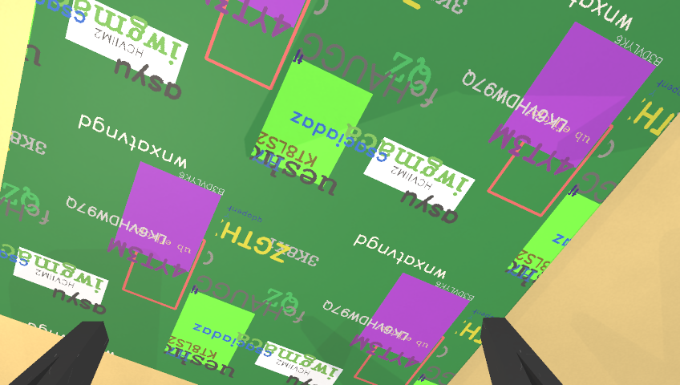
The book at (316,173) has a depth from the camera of 13cm.
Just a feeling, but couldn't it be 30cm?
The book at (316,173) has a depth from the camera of 13cm.
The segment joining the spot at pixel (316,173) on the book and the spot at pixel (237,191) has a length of 2cm.
